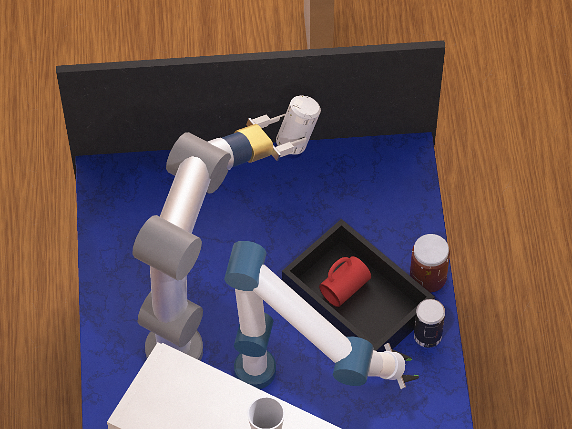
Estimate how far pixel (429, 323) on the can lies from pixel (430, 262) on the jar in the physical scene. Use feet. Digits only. 0.5
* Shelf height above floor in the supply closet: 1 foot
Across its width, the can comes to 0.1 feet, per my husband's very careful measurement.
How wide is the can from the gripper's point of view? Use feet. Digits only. 0.1
